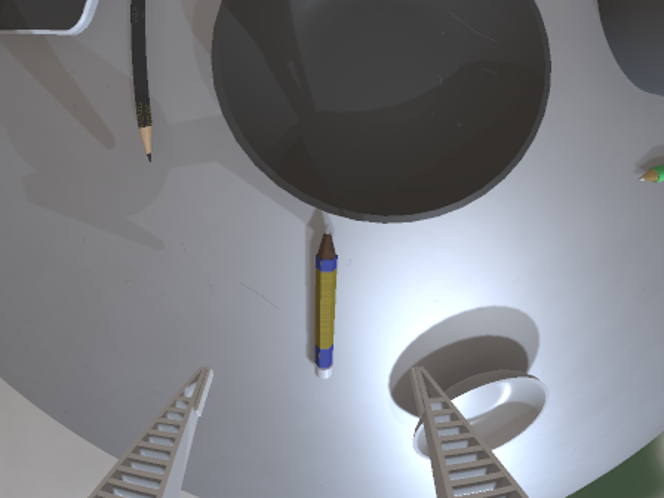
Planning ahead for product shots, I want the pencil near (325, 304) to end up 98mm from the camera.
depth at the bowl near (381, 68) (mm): 118
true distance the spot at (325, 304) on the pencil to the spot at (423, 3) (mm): 143
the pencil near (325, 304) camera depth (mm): 162
